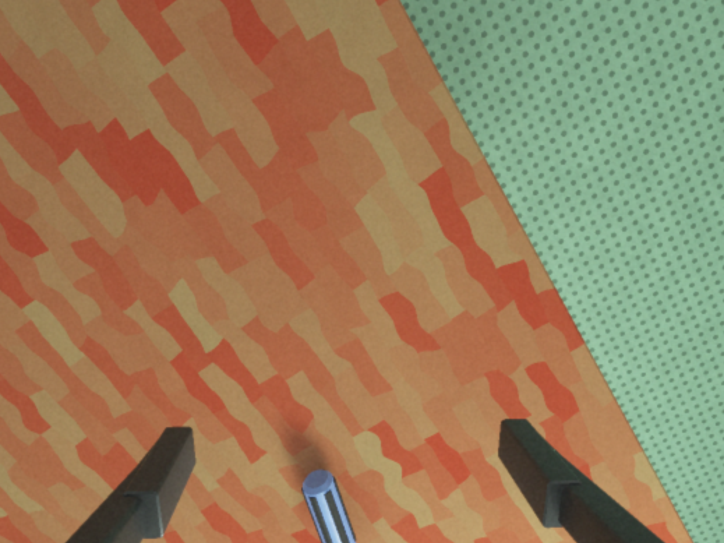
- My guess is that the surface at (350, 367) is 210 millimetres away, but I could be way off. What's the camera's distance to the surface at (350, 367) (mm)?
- 290 millimetres
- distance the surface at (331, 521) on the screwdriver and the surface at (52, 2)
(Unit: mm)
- 378 millimetres
